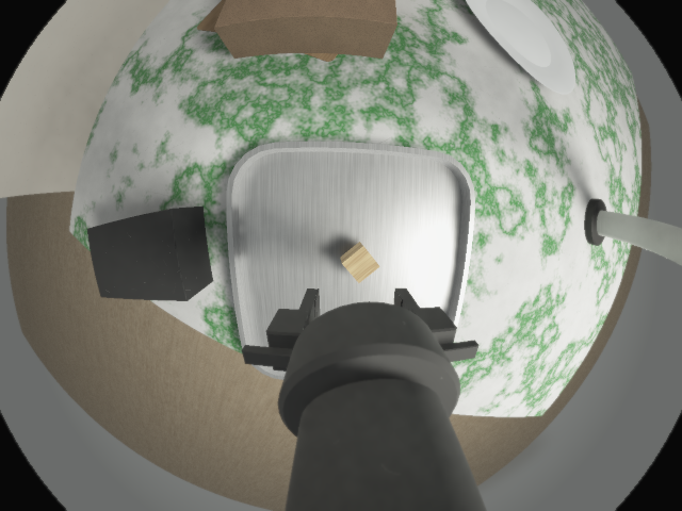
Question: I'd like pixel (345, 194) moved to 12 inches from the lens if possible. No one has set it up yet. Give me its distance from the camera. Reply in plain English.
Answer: It's about 9 inches away.

